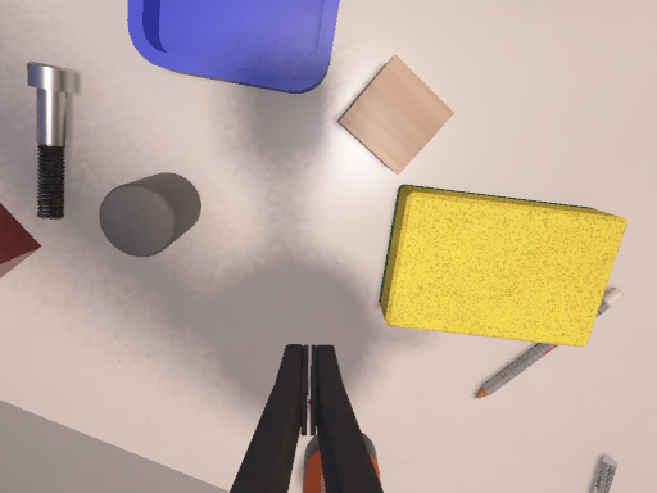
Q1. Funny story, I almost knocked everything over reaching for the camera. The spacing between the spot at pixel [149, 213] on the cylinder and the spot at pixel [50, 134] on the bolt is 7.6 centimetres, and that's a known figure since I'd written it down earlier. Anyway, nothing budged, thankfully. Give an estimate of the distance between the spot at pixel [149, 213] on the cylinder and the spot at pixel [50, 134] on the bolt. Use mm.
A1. 76 mm

